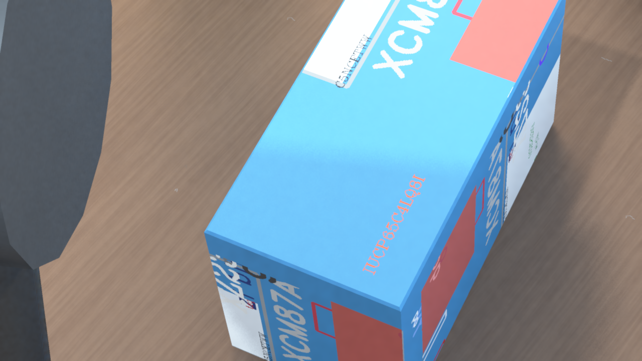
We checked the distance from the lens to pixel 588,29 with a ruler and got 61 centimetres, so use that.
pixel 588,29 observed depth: 61 centimetres
